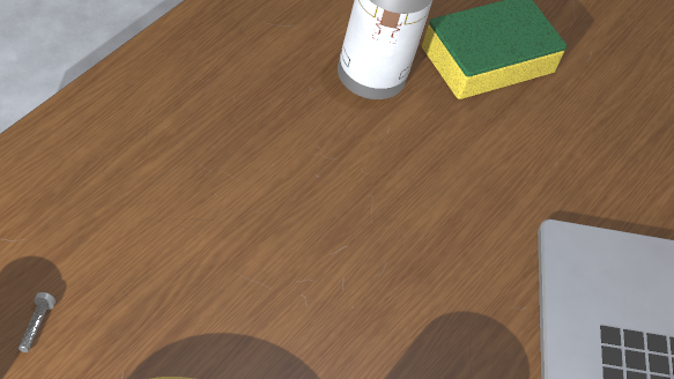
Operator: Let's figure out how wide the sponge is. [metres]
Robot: I'd estimate 0.078m.
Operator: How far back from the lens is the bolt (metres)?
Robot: It's roughly 0.94m from the lens.
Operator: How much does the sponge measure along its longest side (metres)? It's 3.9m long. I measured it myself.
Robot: 3.9m can't be right. It looks like about 0.117m.
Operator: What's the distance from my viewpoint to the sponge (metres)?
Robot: 1.144m from the camera.
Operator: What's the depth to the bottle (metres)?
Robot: 1.047m from the camera.
